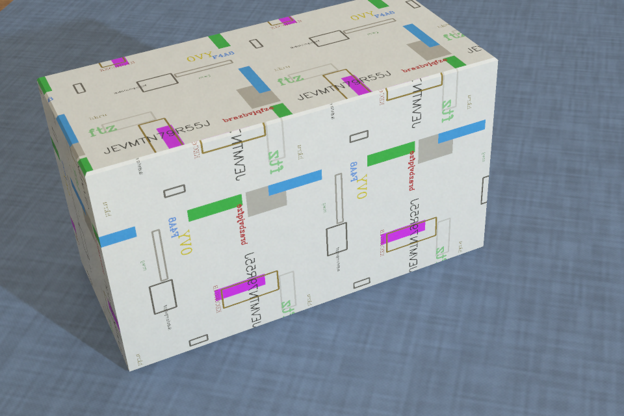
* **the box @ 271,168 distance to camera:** 28.6 centimeters
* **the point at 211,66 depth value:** 30.6 centimeters
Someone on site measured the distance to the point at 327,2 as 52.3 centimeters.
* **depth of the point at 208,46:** 31.7 centimeters
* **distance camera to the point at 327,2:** 52.3 centimeters
